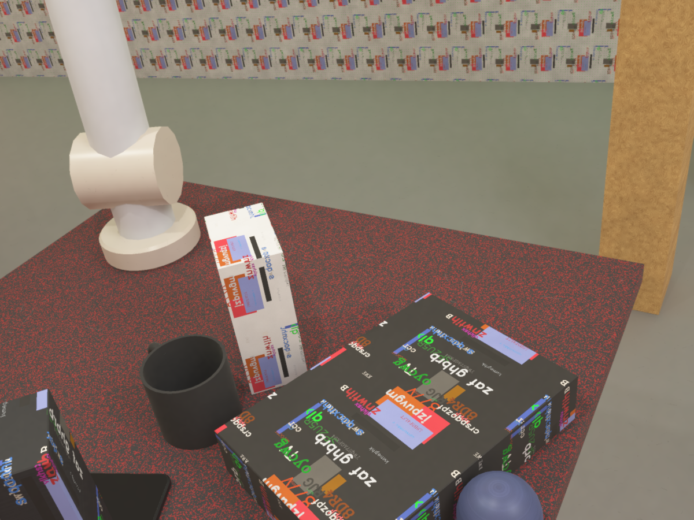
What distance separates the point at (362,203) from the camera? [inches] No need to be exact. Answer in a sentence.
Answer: The point at (362,203) is at a depth of 99 in.
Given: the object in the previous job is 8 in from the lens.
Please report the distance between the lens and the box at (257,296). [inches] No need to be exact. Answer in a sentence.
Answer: The depth of the box at (257,296) is 27 in.
